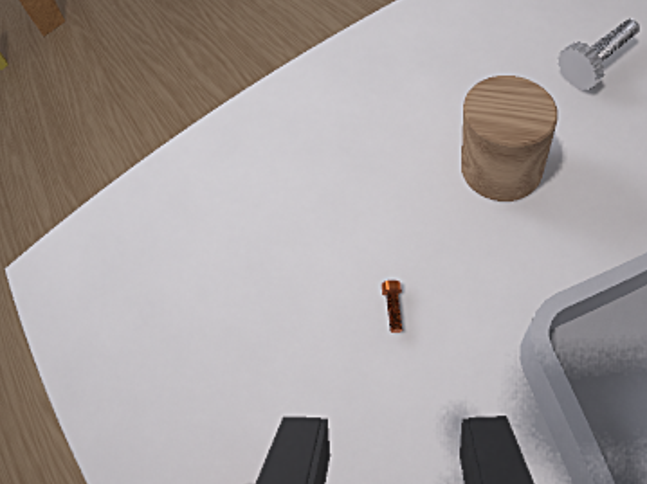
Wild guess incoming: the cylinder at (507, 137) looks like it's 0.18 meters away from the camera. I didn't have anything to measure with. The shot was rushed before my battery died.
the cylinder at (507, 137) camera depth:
0.219 meters.
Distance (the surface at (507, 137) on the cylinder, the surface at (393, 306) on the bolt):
0.092 meters.
